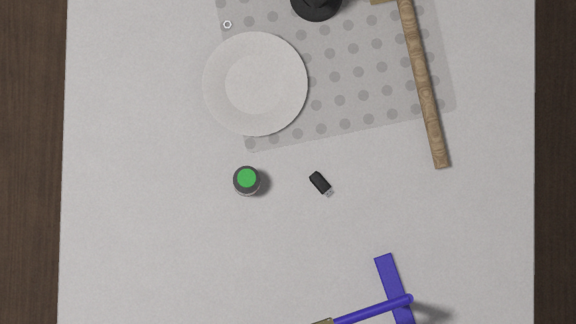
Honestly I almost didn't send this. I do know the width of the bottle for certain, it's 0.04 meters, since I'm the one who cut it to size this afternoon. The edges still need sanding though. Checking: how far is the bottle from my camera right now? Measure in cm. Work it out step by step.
Real span ≈ 4.0 cm, as given
Edges: (233, 181), (259, 181)
Span in pixels = 259 − 233 = 26 px
Focal length ≈ 2110 px
Distance = focal length × real span / span in pixels = 2110 × 4.0 / 26 = 324.6 cm
